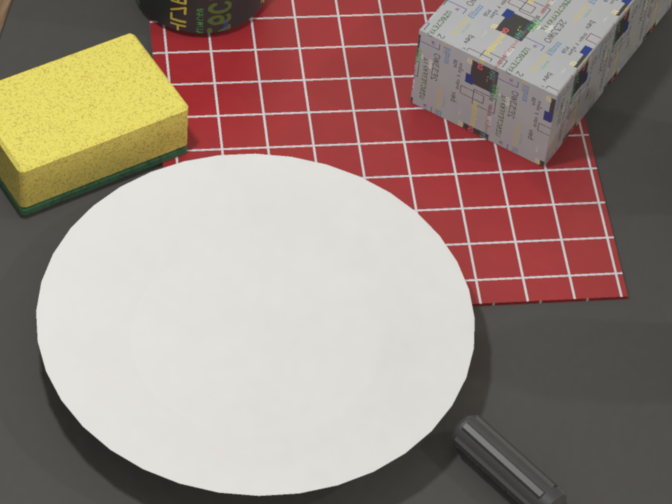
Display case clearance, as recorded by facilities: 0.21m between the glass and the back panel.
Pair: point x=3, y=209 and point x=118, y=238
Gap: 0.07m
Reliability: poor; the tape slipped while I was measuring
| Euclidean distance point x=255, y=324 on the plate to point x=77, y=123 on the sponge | 0.16m |
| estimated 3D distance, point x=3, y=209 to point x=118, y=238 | 0.08m |
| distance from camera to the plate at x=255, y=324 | 1.41m |
